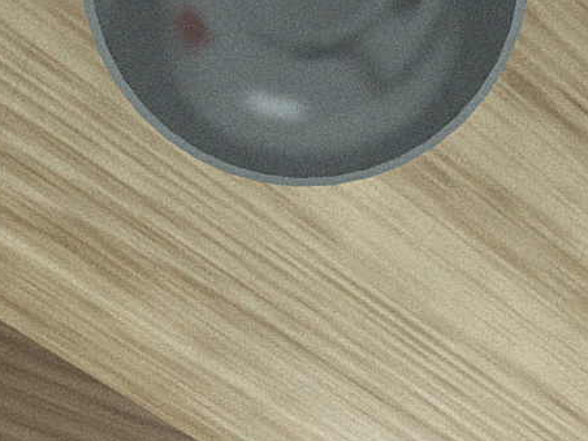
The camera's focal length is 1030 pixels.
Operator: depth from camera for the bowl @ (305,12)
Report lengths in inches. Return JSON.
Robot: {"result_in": 13.3}
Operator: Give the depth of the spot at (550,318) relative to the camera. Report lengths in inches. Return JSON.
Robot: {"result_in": 15.5}
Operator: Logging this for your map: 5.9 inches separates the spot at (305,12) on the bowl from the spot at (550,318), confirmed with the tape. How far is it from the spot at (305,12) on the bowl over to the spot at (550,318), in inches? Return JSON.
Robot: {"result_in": 5.9}
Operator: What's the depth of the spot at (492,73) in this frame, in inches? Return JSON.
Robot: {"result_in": 11.8}
